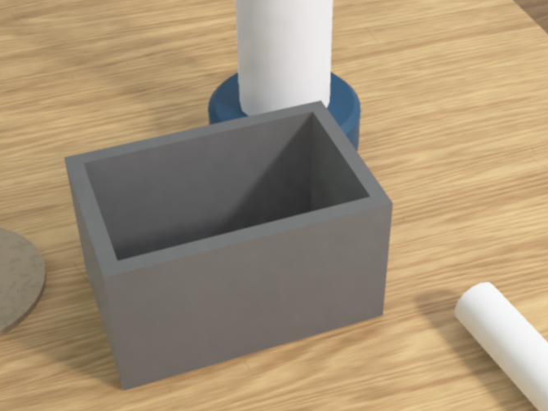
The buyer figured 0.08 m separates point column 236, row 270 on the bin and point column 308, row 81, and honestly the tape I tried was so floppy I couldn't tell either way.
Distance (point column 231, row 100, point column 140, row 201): 0.11 m.
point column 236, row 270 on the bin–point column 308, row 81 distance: 0.15 m.
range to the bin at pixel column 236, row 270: 0.45 m.
